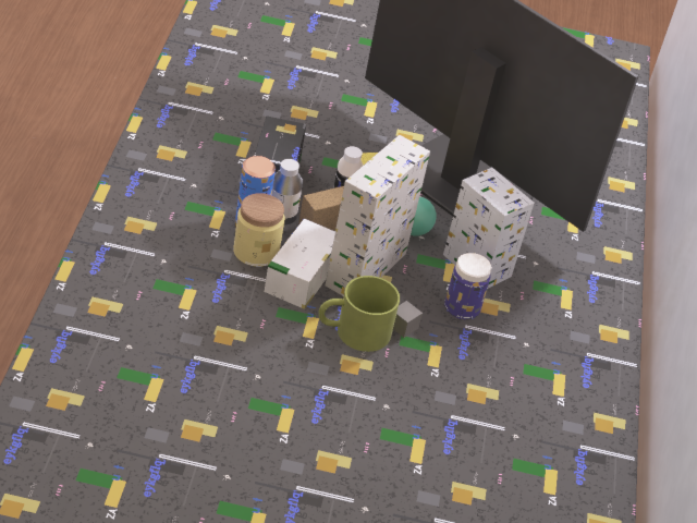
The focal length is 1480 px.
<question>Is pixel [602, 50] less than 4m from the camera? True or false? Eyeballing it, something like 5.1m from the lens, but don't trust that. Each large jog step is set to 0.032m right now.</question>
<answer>True.</answer>
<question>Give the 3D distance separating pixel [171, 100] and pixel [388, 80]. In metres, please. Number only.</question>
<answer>0.4</answer>
